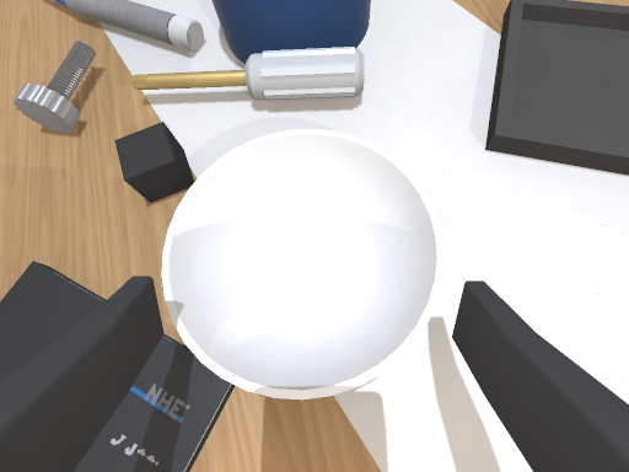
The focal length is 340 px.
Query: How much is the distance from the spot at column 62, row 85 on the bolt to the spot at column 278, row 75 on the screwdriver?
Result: 132 millimeters
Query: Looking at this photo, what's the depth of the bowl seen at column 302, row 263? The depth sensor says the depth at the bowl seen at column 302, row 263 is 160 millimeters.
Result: 160 millimeters
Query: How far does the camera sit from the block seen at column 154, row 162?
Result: 162 millimeters
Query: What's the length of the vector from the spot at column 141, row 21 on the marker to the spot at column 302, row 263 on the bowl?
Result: 194 millimeters
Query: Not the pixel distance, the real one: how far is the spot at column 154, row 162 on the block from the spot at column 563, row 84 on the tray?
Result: 221 millimeters
